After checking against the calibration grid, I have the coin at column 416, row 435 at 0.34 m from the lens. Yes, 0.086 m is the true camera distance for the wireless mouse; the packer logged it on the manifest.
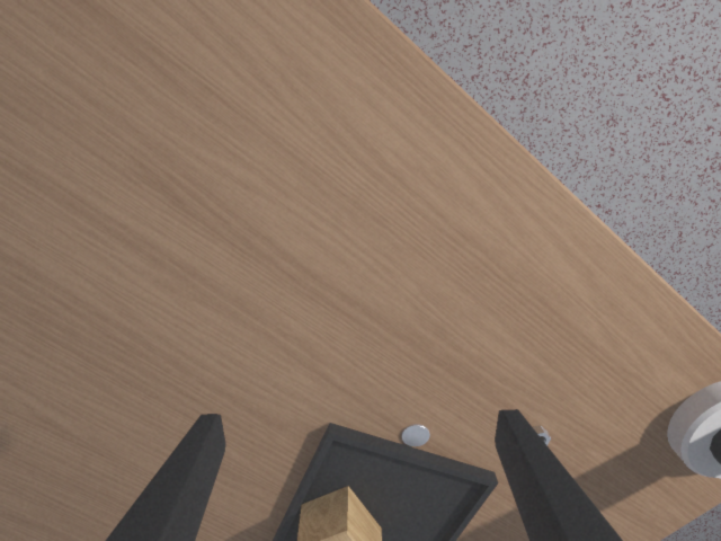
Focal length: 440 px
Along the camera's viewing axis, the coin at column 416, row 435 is 0.34 m out.
